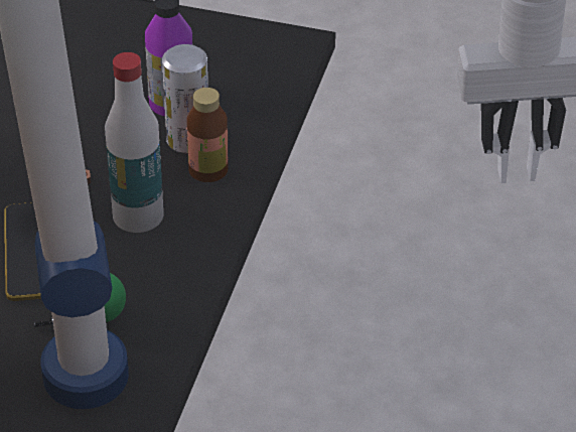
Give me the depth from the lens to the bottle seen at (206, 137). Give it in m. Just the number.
1.82
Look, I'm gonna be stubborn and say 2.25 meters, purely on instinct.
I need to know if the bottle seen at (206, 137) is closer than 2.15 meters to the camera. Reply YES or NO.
YES
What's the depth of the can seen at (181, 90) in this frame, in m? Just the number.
1.83
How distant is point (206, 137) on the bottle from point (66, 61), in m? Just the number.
0.48
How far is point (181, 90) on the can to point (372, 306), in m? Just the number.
1.03
